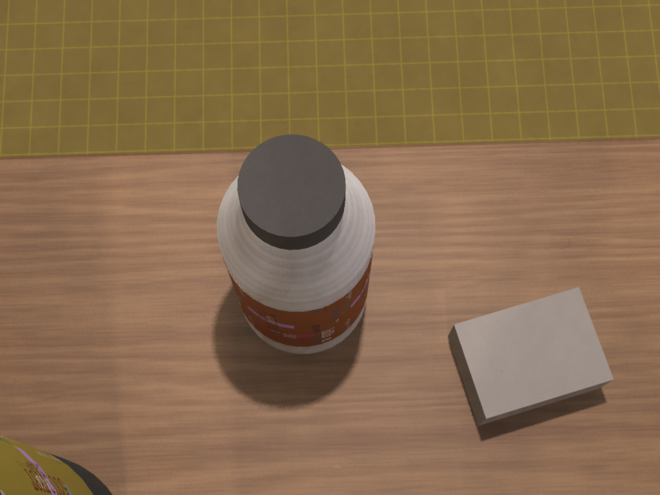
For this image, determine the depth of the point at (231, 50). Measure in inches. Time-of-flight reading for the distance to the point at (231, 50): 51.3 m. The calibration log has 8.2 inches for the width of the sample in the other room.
It looks closer to 51.3 inches, so I'd double-check that 51.3 m.
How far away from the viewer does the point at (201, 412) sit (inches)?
about 15.7 inches
